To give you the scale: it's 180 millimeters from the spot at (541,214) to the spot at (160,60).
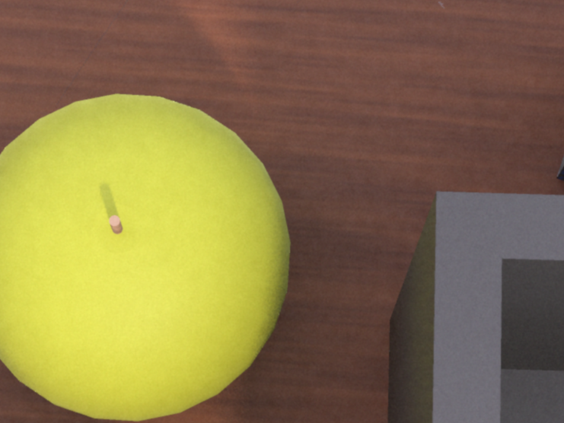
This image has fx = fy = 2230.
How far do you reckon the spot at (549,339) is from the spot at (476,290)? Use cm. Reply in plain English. It comes to 9.9cm.
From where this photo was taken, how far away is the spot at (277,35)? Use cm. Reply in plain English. 53.9cm.
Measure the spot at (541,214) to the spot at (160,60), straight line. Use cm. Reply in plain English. Based on your figure, 18cm.
